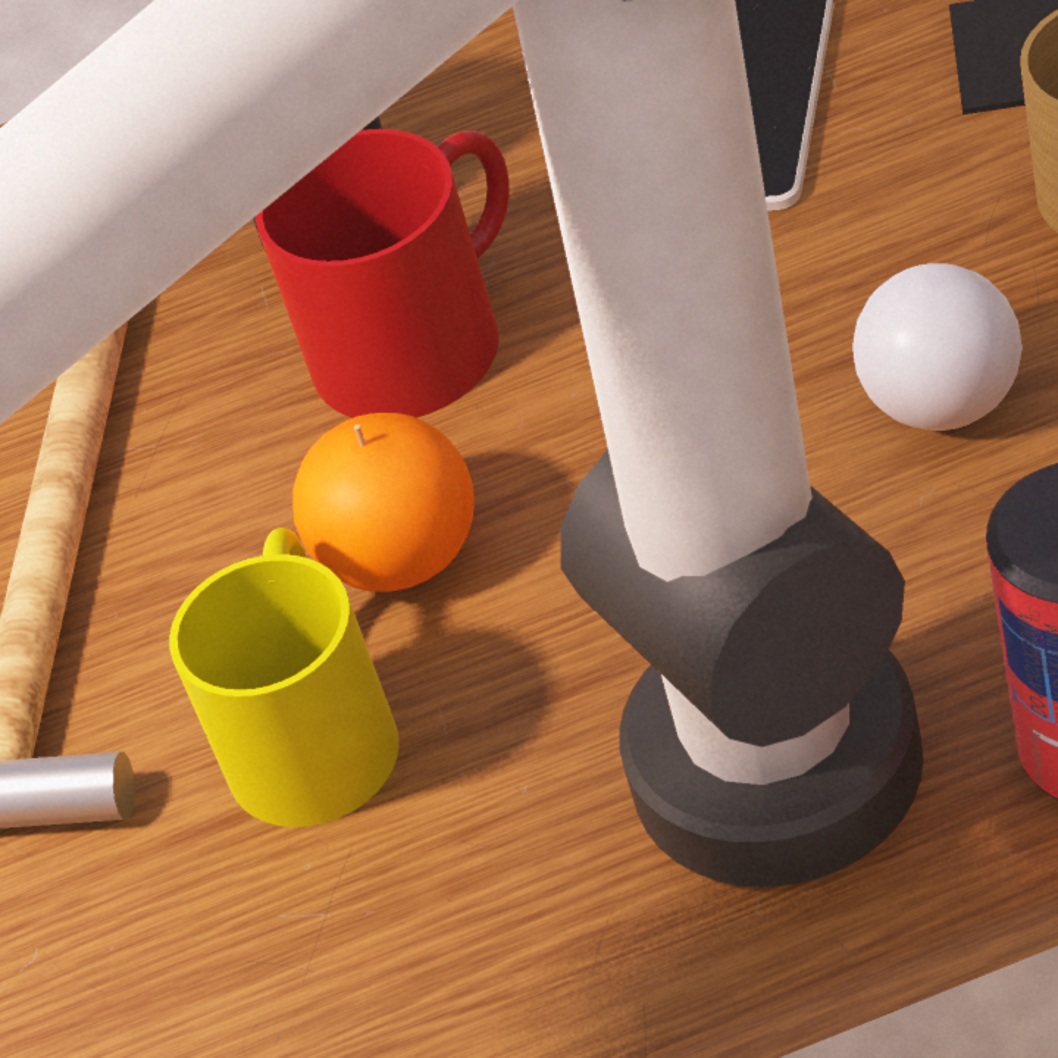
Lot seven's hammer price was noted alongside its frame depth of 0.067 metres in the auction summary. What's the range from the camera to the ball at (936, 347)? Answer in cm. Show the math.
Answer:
Physical size: about 6.5 cm
Edges: (862, 384), (1012, 309)
Apparent size = sqrt((1012 - 862)^2 + (384 - 309)^2) = 168 px
Focal length: about 3160 px
Distance from the camera = focal length * physical size / apparent size = 3160 * 6.5 / 168 = 122.3 cm
